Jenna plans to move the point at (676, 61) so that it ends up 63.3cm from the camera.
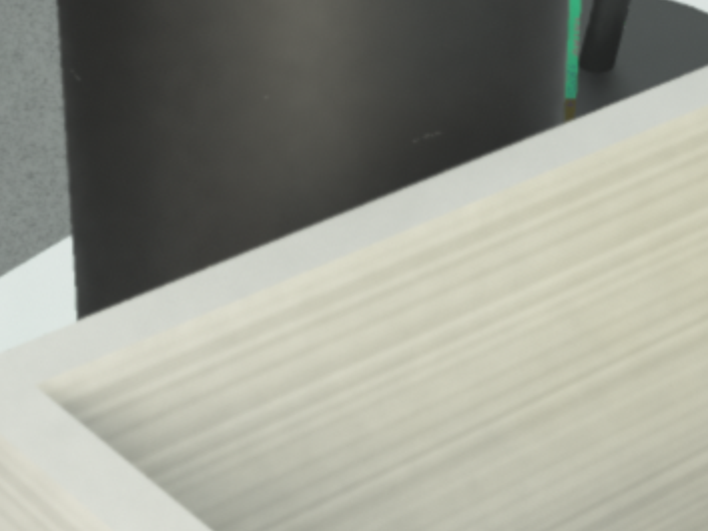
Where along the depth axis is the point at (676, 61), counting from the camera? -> Roughly 85.7cm.
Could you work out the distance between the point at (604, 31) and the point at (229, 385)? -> Roughly 49.5cm.
